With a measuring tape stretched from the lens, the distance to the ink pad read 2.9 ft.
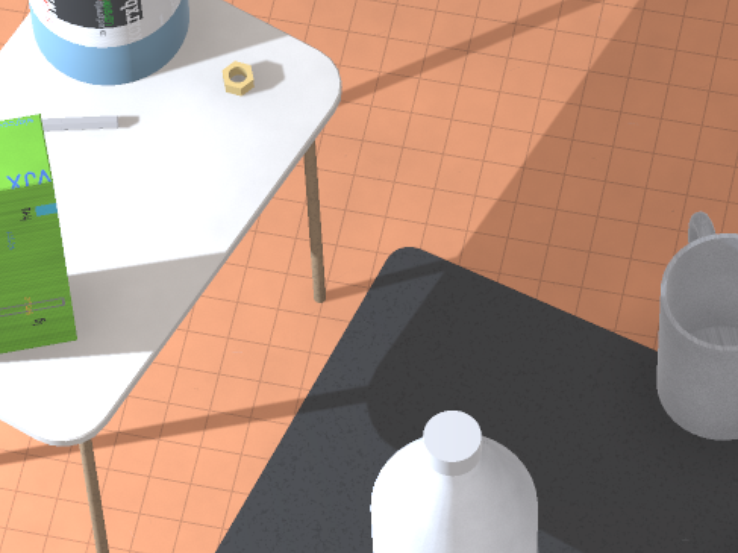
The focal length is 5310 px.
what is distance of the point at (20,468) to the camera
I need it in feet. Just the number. 10
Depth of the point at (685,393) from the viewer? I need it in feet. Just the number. 10
